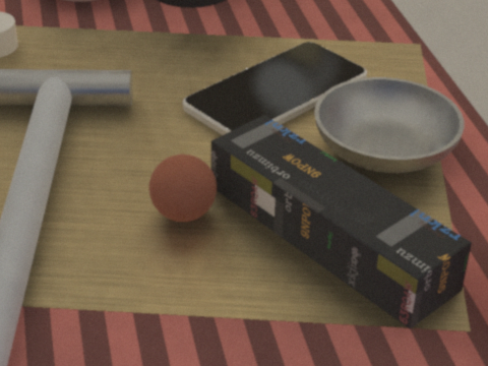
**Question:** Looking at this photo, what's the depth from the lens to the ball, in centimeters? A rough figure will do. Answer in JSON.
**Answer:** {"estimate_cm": 60}

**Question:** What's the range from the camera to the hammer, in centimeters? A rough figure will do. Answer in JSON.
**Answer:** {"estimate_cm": 59}

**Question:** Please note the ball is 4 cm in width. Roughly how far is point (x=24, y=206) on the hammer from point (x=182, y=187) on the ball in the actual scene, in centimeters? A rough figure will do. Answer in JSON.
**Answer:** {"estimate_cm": 9}

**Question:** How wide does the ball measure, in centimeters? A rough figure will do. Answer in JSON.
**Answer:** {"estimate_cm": 4}

